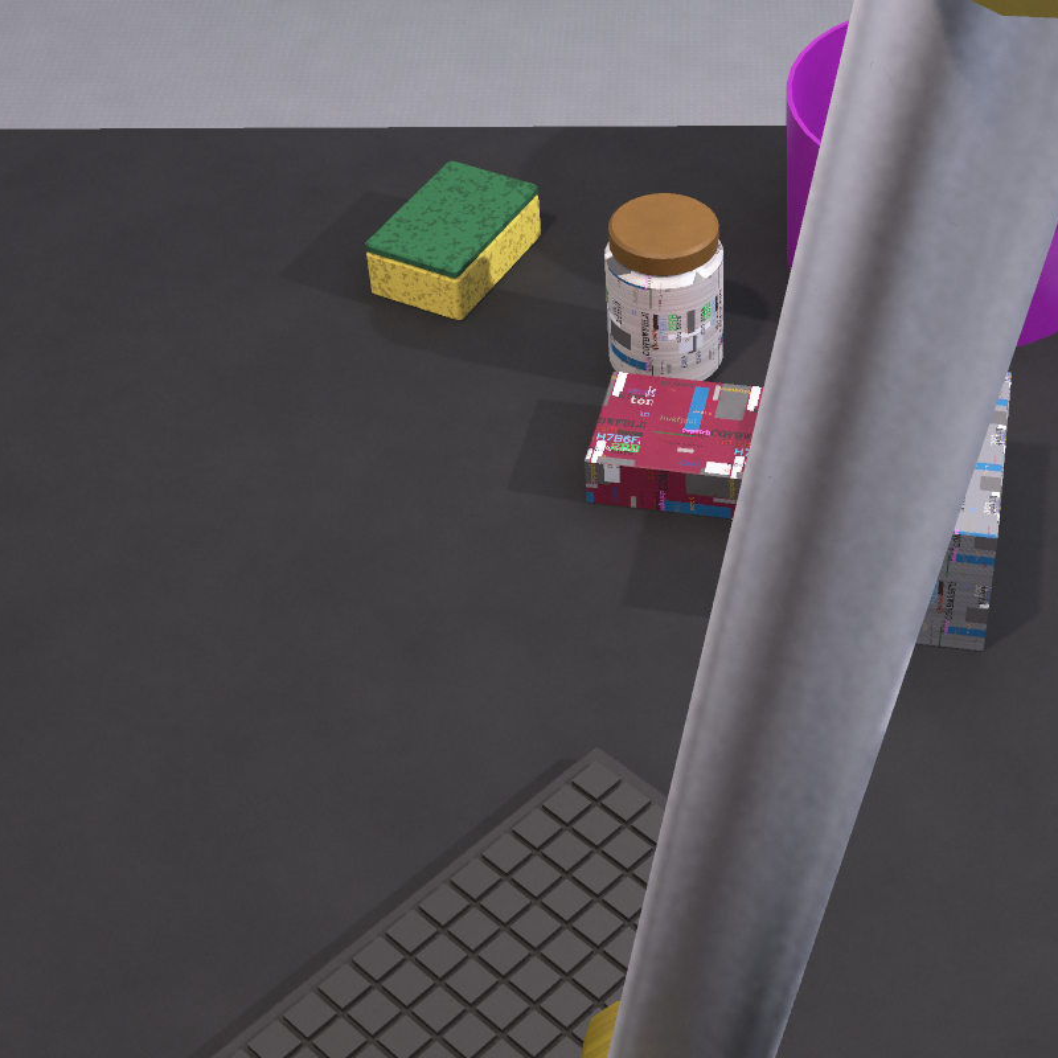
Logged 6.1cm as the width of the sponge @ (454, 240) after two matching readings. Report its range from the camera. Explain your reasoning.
True size = 6.1 cm (given)
Endpoints: (411, 199), (498, 280)
Size in pixels = sqrt((498 - 411)**2 + (280 - 199)**2) = 119 px
Focal length ~ 2120 px
Depth = focal length * true size / size in pixels = 2120 * 6.1 / 119 = 108.7 cm
